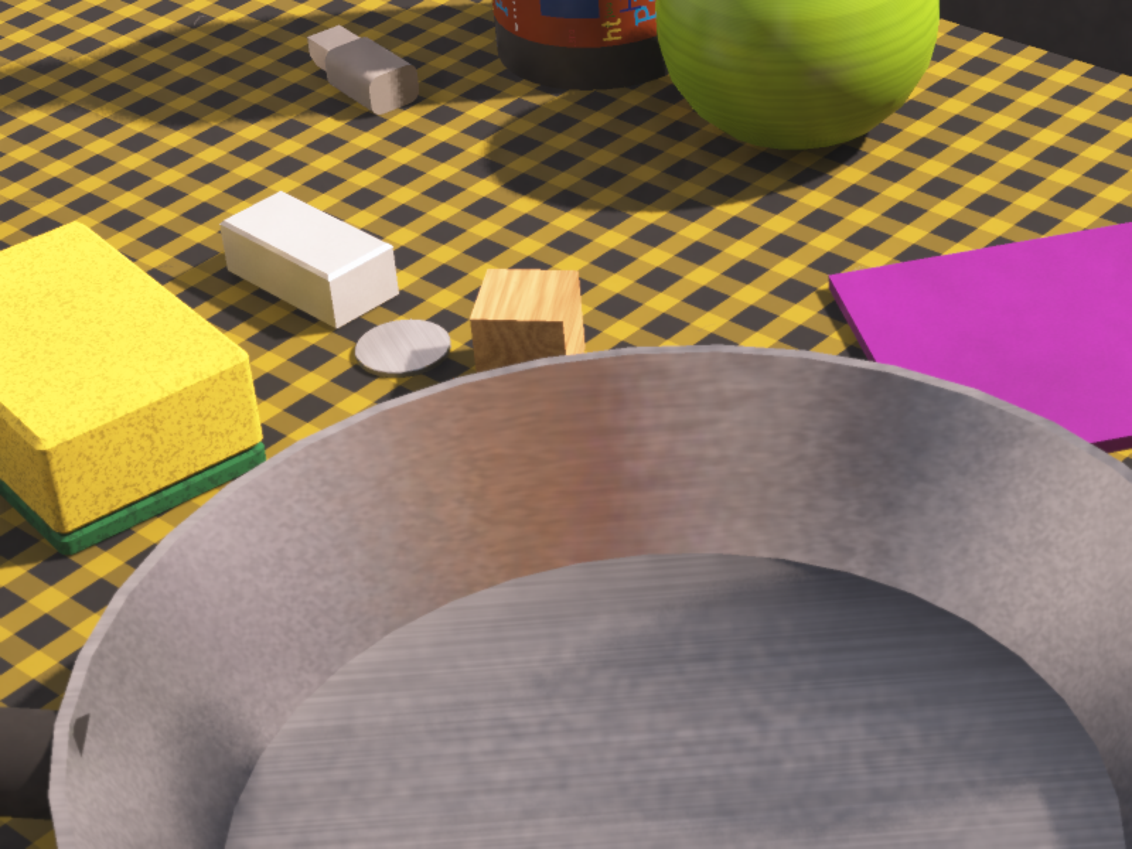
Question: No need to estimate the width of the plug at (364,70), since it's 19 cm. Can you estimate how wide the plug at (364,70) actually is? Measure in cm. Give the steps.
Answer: 19 cm can't be right, so I'll go by the picture.
Distance from the camera ≈ 81.6 cm
Endpoints: (345, 93), (376, 44)
Apparent size = √((376 - 345)² + (93 - 44)²) = 58 px
Focal length ≈ 2580 px
Physical size = distance from the camera · apparent size / focal length = 81.6 · 58 / 2580 = 1.8 cm
